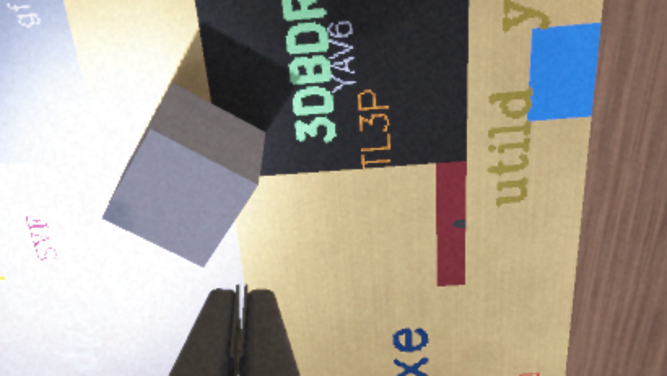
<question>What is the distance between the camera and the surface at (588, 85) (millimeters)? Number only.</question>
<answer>217</answer>
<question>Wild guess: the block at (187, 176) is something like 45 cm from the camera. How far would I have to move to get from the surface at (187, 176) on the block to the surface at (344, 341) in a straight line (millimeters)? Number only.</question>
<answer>101</answer>
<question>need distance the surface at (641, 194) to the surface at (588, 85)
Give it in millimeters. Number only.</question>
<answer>44</answer>
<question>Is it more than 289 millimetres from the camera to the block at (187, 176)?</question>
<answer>no</answer>
